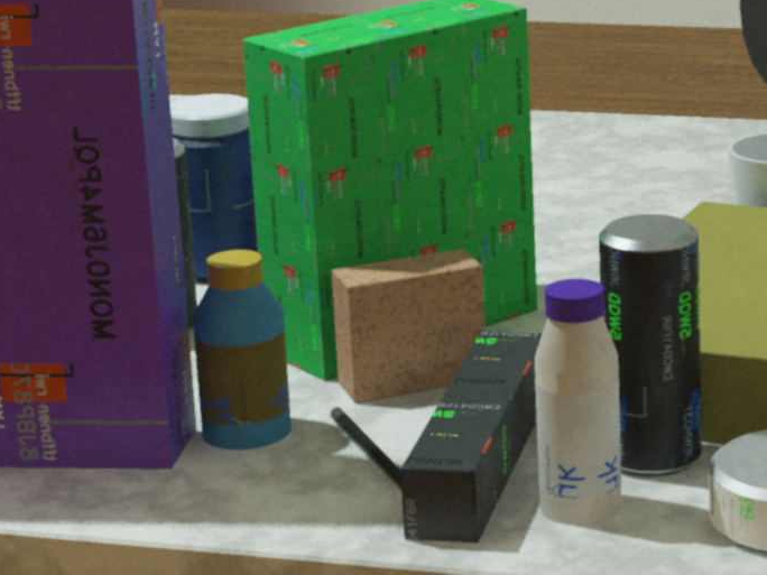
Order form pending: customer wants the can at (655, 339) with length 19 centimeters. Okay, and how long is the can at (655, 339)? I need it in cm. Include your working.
Depth: about 121.9 cm
Endpoints: (647, 214), (655, 475)
Size in the image = sqrt((655 - 647)^2 + (475 - 214)^2) = 261 px
Focal length: about 2280 px
Physical size = depth * size in the image / focal length = 121.9 * 261 / 2280 = 14.0 cm
